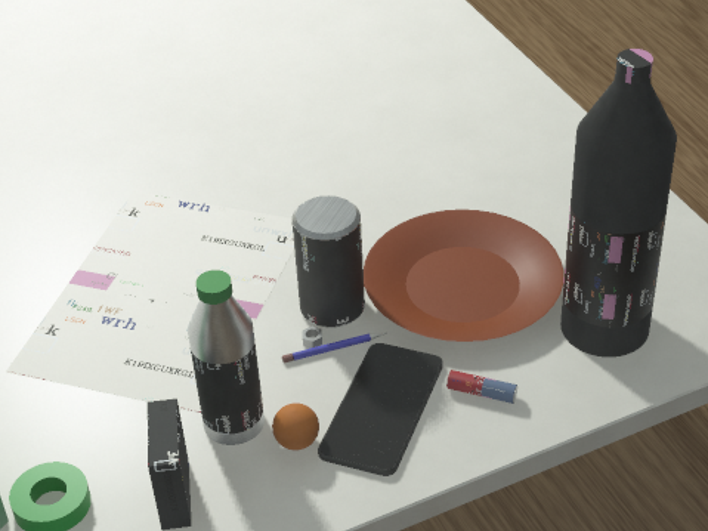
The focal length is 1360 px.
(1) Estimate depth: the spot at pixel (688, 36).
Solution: The depth of the spot at pixel (688, 36) is 319.8 cm.
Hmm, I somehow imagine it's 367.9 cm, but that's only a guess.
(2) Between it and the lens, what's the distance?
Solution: The distance between the lens and the spot at pixel (688, 36) is 319.8 cm.
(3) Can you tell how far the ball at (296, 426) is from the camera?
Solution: The camera sees the ball at (296, 426) at a depth of 121.5 cm.
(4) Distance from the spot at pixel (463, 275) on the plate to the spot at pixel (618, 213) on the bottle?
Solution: In the real scene, the spot at pixel (618, 213) on the bottle and the spot at pixel (463, 275) on the plate are separated by 24.8 cm, point to point.
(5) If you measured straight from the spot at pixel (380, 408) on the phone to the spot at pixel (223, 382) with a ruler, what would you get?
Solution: A string stretched from the spot at pixel (380, 408) on the phone to the spot at pixel (223, 382) would measure 15.8 cm.
